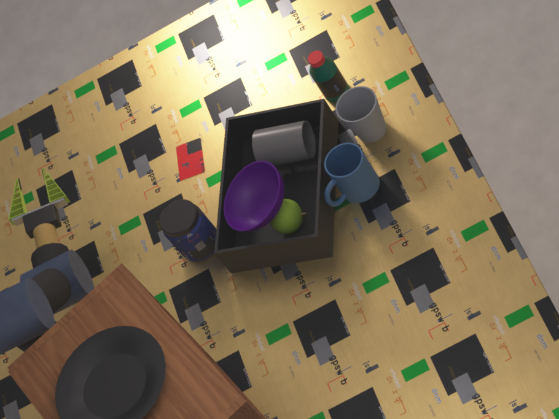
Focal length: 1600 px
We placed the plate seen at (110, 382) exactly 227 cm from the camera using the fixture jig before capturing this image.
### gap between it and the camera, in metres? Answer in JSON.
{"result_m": 2.27}

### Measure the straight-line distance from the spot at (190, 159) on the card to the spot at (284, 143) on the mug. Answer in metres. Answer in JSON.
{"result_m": 0.25}

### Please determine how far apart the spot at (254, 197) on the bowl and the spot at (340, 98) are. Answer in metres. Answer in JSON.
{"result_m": 0.22}

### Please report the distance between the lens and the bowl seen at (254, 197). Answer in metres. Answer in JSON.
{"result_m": 2.7}

